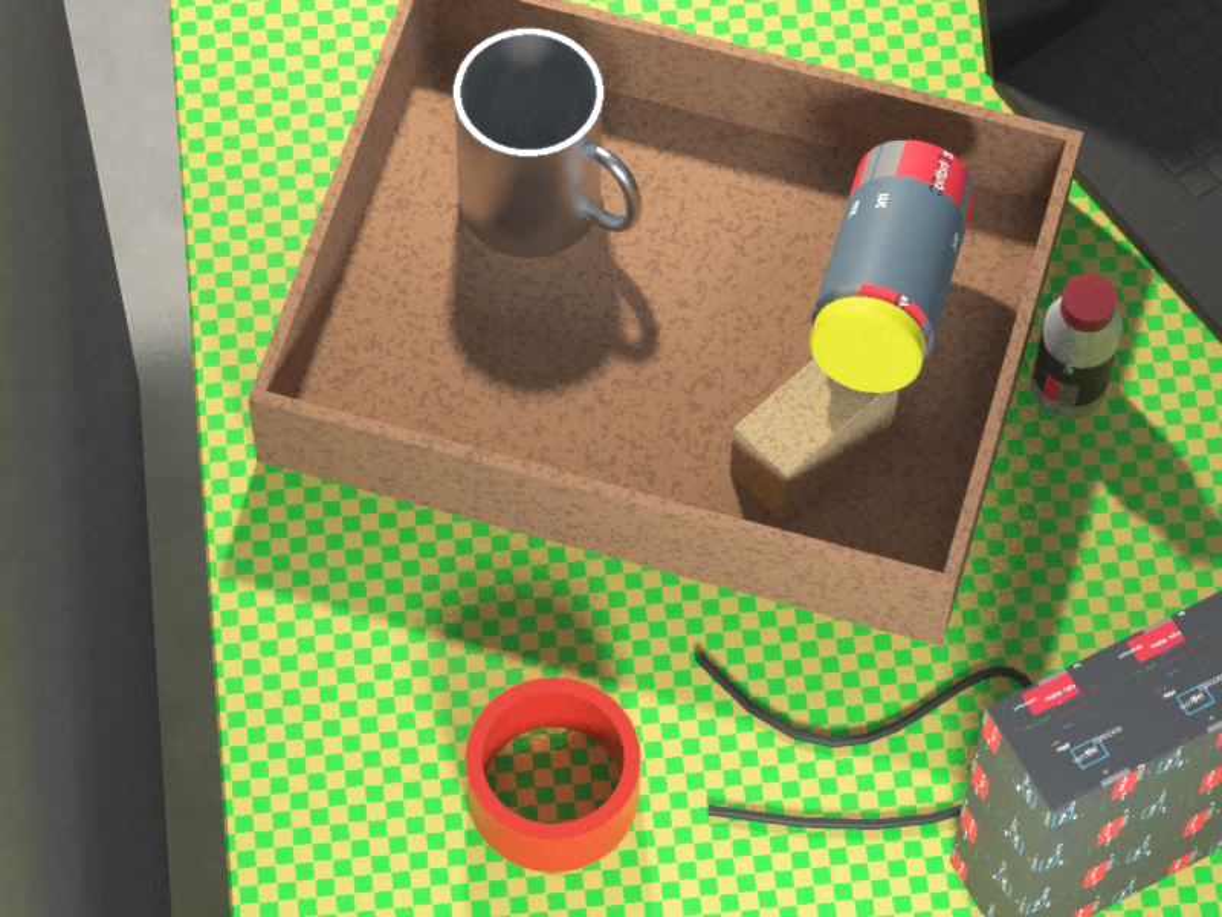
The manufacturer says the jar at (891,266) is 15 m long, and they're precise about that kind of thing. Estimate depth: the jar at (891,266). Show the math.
15 m can't be right, so I'll go by the picture.
Physical size ≈ 15.0 cm
Opposite edges: (854, 388), (927, 144)
Size in the image = √((927 − 854)² + (388 − 144)²) = 255 px
Focal length ≈ 4030 px
Depth = focal length × physical size / size in the image = 4030 × 15.0 / 255 = 237.1 cm
